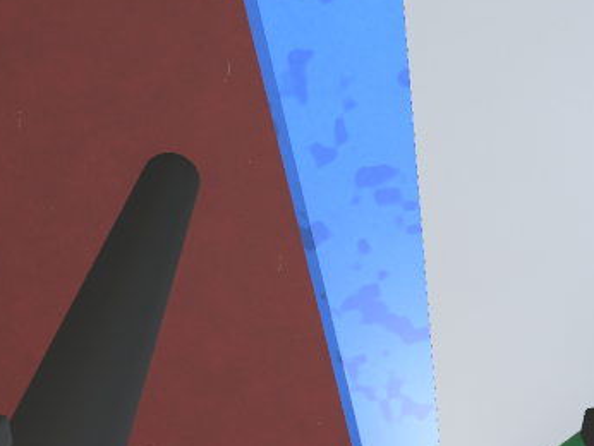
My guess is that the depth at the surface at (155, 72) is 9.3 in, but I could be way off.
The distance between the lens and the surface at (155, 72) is 40.2 in.
